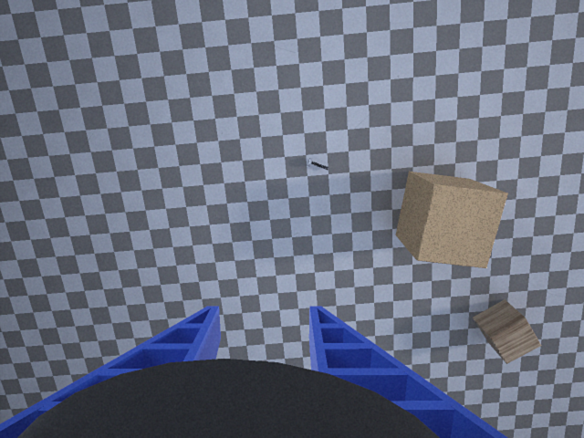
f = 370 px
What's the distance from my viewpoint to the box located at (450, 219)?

roughly 0.356 m

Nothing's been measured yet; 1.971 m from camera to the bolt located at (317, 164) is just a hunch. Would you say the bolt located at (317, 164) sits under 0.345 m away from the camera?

no

